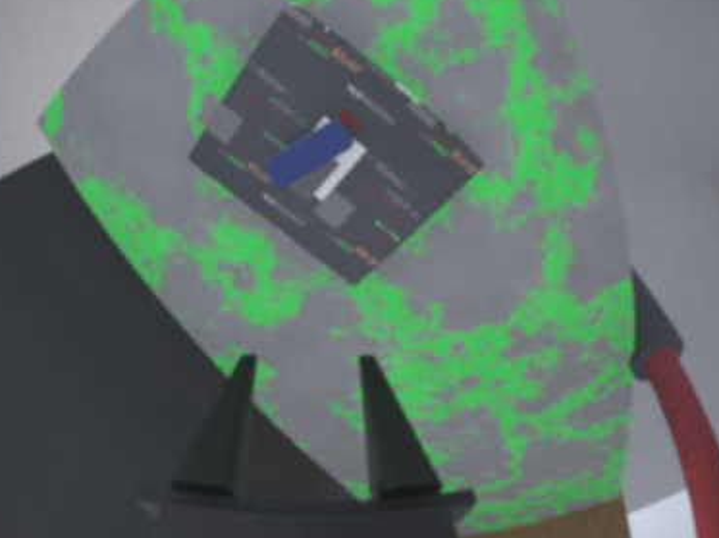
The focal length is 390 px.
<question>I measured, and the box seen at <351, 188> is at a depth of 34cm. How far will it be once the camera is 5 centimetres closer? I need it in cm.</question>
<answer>Going by the figure you gave, it's 29 centimetres.</answer>
